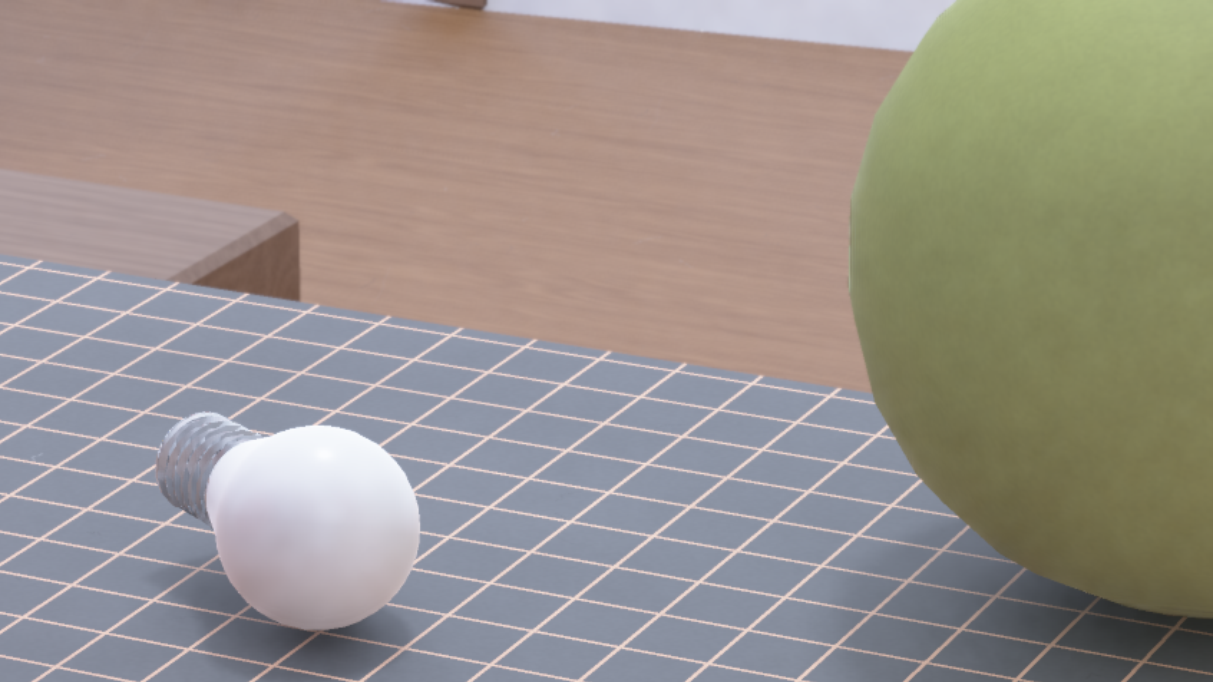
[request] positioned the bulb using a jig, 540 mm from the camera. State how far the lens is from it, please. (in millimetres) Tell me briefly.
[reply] 540 mm.
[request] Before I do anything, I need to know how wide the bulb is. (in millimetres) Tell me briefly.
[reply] 21 mm wide.
